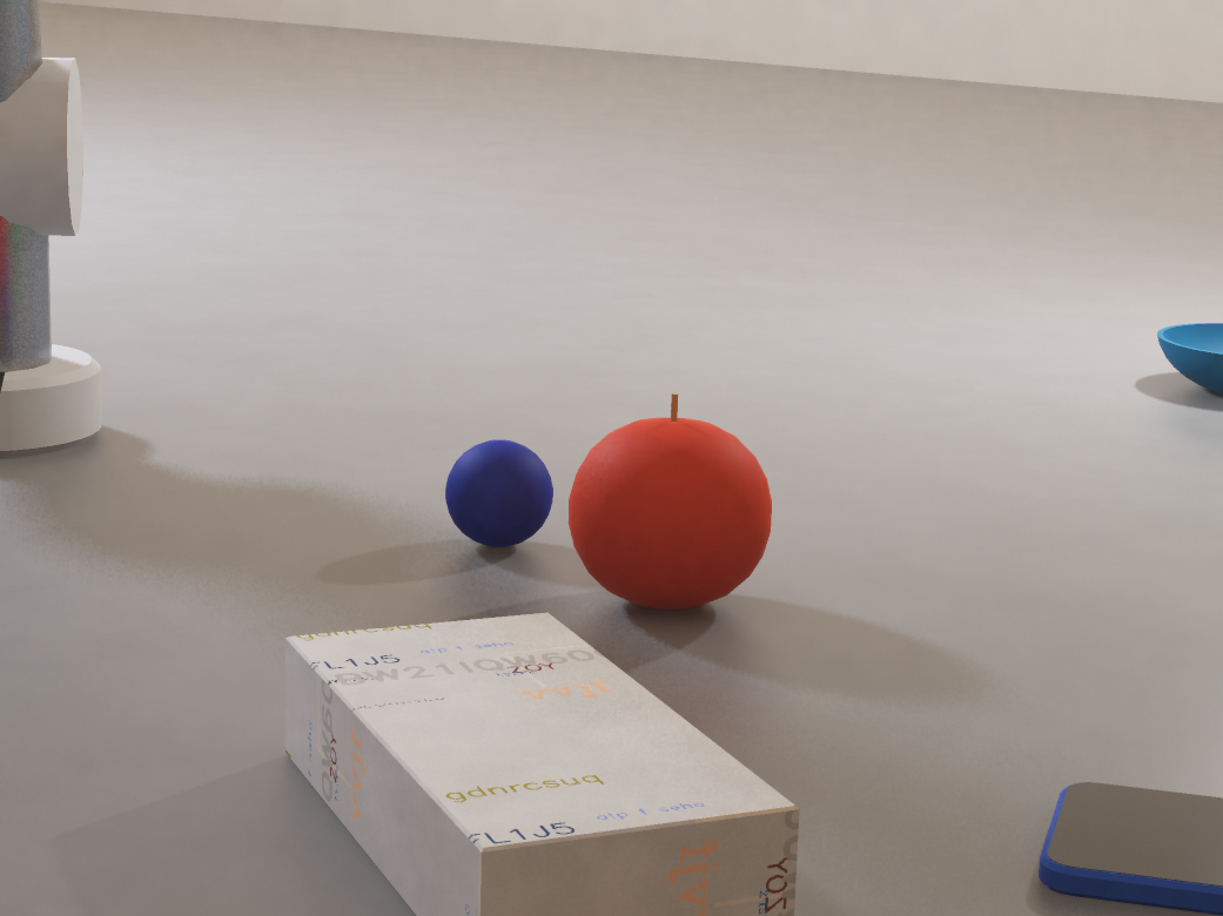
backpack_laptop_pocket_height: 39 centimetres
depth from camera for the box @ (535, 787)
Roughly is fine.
The depth is 62 centimetres.
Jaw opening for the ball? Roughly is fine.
Just about 4 centimetres.
